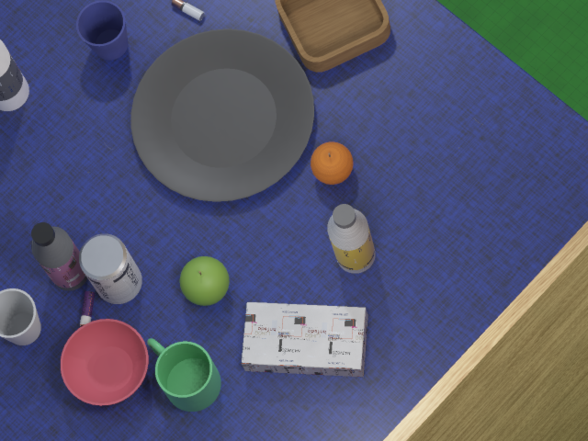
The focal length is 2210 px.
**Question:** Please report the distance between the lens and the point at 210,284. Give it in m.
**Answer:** 3.02 m.

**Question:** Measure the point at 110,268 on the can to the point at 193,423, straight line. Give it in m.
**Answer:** 0.24 m.

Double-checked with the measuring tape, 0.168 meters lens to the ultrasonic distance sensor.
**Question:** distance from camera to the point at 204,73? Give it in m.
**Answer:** 3.18 m.

